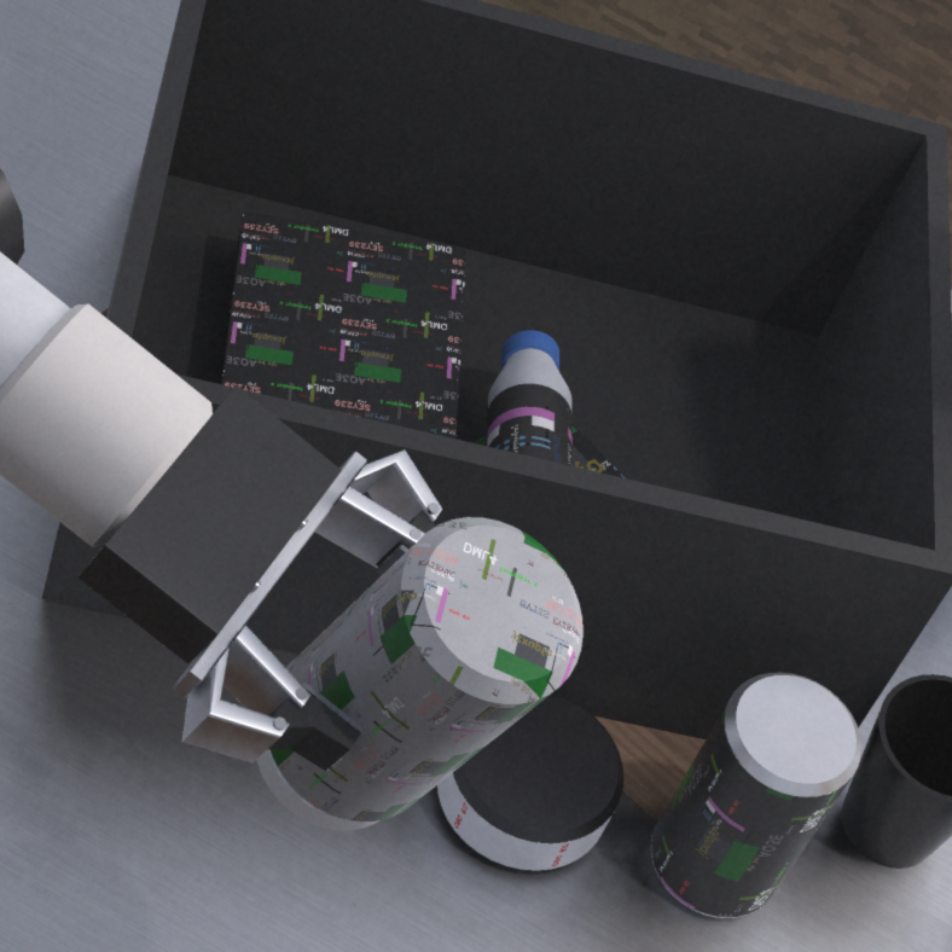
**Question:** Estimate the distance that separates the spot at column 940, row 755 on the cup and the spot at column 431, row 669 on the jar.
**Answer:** 49cm

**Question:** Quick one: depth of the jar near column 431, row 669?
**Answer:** 98.4cm

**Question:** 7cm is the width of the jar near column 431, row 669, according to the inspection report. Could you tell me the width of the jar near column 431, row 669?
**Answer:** 7cm

